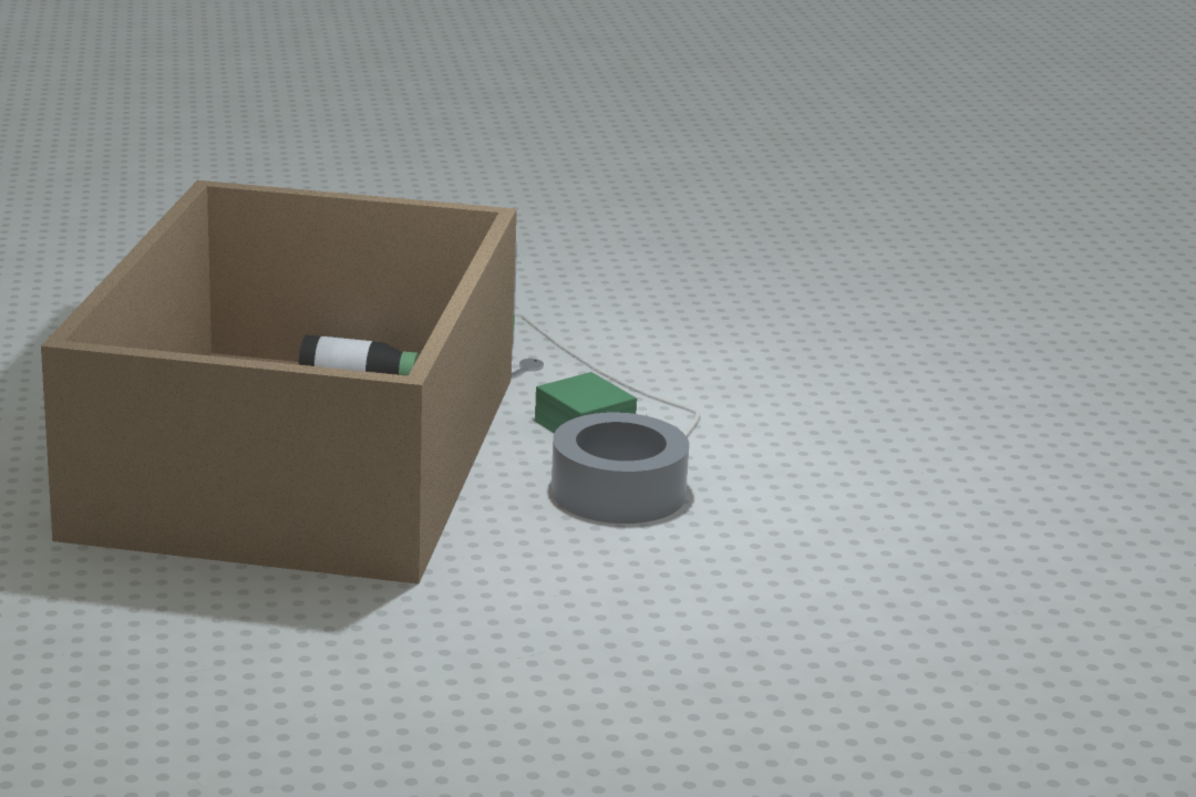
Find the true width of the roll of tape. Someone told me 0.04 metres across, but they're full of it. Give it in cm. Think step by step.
Distance from the camera ≈ 191.7 cm
Endpoints: (551, 465), (686, 470)
Size in pixels = sqrt((686 - 551)^2 + (470 - 465)^2) = 135 px
Focal length ≈ 2320 px
Actual size = distance from the camera * size in pixels / focal length = 191.7 * 135 / 2320 = 11.2 cm
